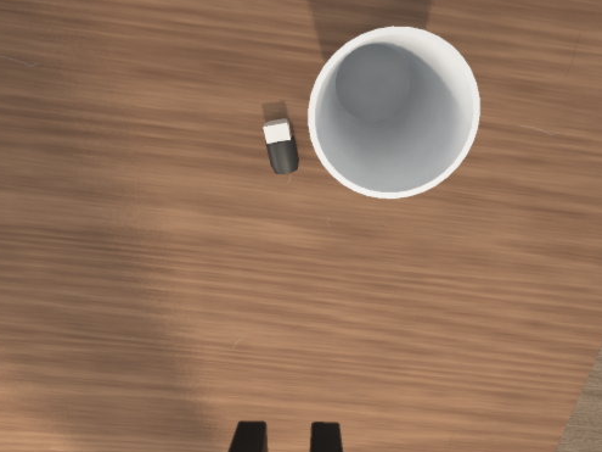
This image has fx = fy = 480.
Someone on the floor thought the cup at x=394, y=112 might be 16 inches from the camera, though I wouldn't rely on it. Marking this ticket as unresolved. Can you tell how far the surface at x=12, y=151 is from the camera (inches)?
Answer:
About 13.9 inches.
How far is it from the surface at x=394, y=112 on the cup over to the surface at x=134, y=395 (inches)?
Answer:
About 13.1 inches.
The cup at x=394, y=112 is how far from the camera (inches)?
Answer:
About 12.7 inches.
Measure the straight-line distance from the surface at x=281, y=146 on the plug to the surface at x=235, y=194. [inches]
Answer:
About 2.3 inches.
